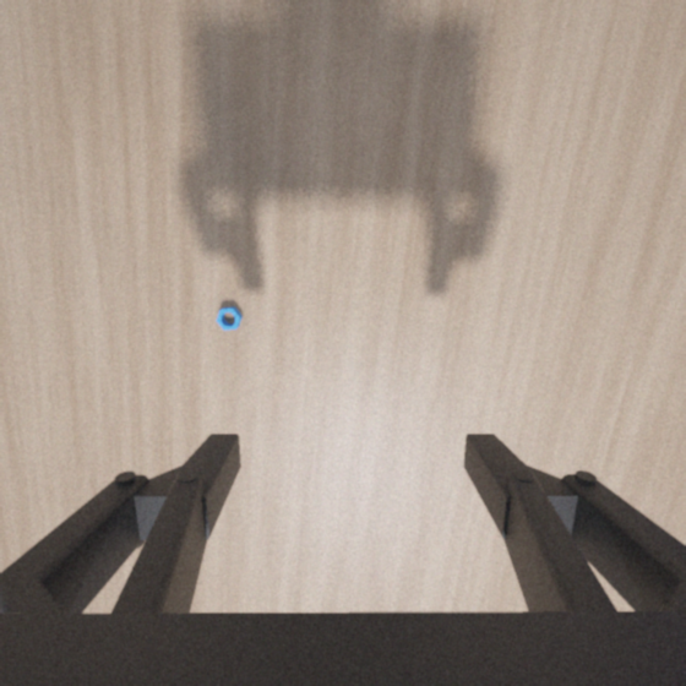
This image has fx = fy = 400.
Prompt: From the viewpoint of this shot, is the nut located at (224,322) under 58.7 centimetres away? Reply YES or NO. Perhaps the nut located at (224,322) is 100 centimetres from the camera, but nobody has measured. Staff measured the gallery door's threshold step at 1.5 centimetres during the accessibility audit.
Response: YES.

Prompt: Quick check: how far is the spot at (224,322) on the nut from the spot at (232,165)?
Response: 6.8 centimetres.

